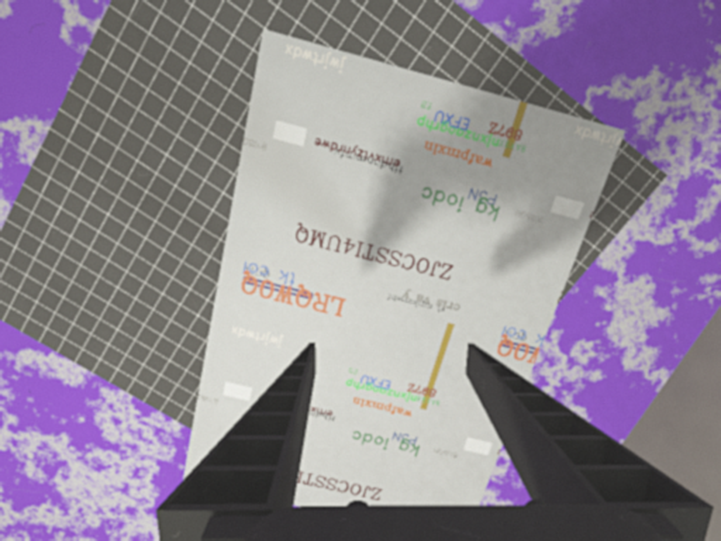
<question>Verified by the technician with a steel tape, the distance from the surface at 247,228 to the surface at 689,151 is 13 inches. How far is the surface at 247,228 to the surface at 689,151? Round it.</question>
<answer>13 inches</answer>
